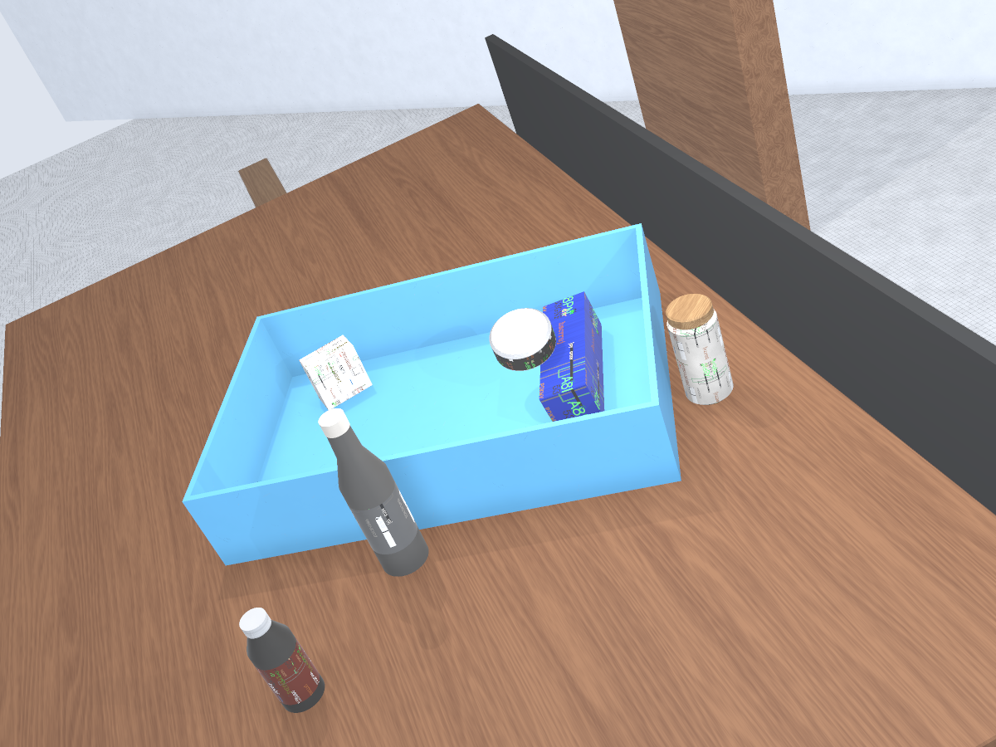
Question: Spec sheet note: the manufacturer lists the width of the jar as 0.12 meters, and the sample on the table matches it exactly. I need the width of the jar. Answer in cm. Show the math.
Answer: Physical size = 12.0 cm (from the question)
There's nothing to calculate: the width is 12.0 cm.
